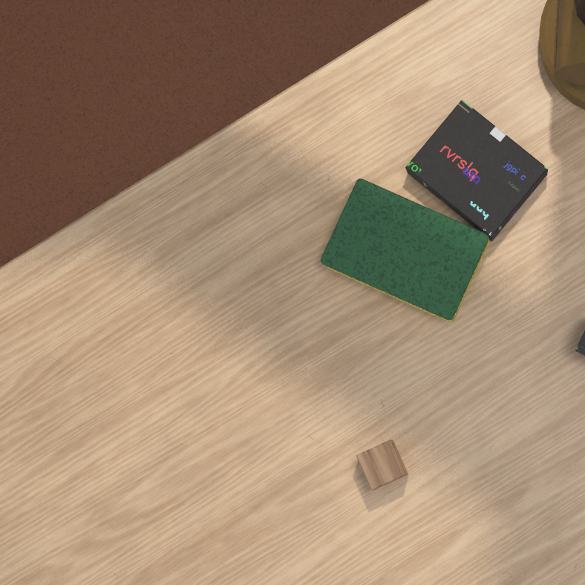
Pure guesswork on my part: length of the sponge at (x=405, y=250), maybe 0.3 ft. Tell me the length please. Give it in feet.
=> About 0.4 ft.
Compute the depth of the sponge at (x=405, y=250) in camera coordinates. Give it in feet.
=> 4.5 ft, roughly.
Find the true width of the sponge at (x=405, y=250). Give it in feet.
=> Somewhere near 0.2 ft.
